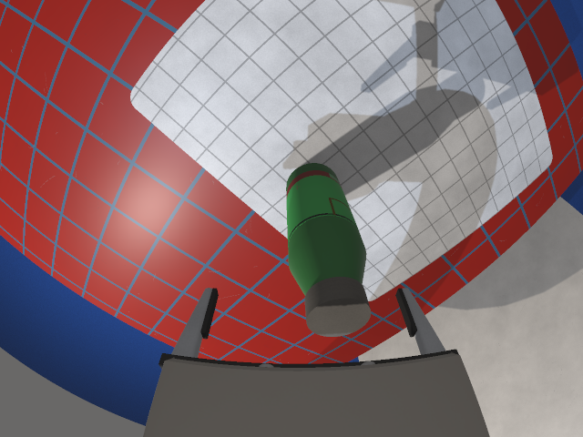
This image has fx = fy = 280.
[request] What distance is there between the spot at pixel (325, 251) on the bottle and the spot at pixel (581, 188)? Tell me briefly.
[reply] Estimated: 1873 millimetres.
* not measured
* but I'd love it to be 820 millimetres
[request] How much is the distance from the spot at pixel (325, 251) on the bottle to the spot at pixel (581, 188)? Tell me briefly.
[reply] Somewhere around 1873 millimetres.
